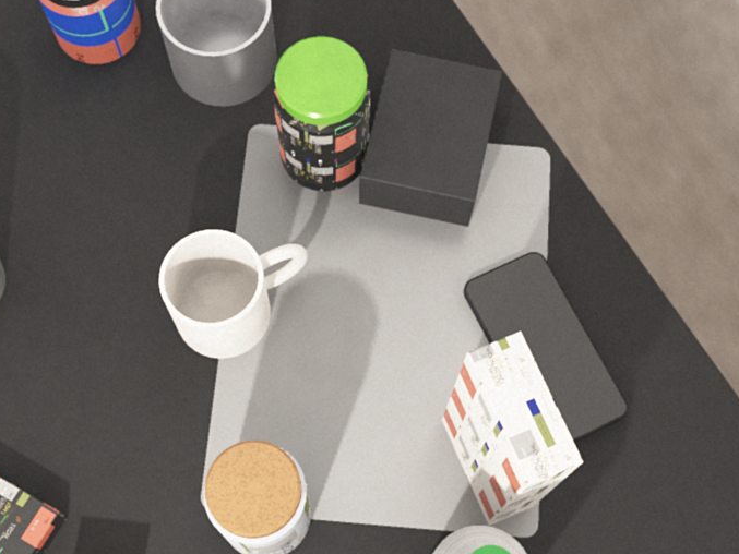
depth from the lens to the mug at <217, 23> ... 95.3 centimetres
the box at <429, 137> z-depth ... 86.8 centimetres
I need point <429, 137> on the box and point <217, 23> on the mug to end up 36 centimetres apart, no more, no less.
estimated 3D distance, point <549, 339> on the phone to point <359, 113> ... 22.5 centimetres
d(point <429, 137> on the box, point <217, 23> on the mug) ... 22.1 centimetres
